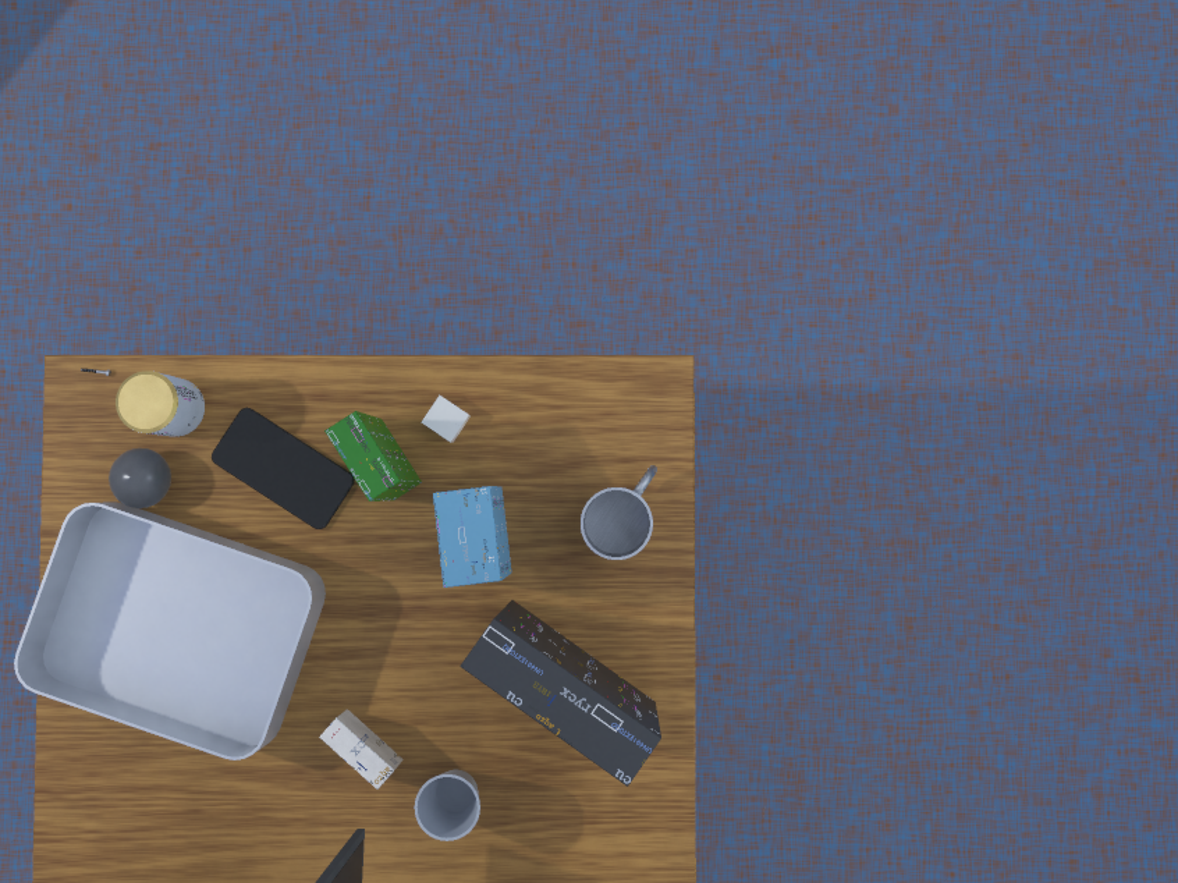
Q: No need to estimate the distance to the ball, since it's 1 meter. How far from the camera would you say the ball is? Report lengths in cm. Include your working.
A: Distance from the camera = 100.0 cm (your figure)
No estimate is needed, so the answer is 100.0 cm.
